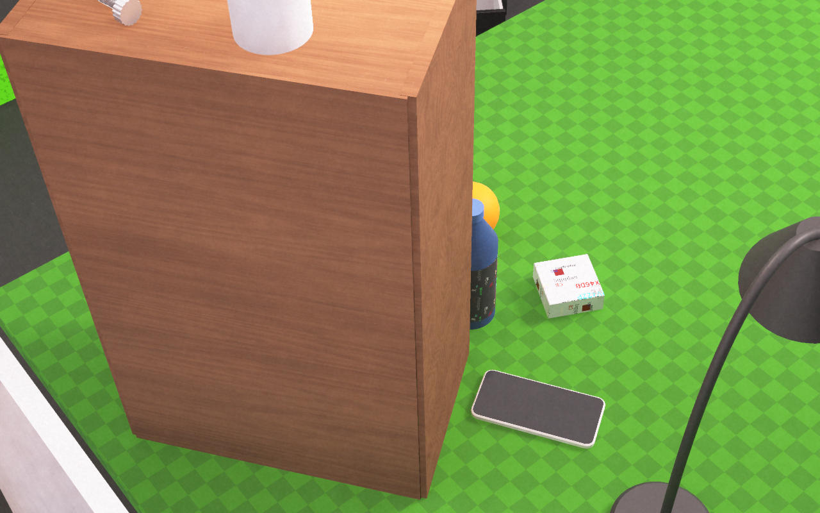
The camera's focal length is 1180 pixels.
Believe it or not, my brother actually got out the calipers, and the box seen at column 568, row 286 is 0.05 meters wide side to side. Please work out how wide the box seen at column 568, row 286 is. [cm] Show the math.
Real size = 5.0 cm (as stated)
There's nothing to calculate: the width is 5.0 cm.
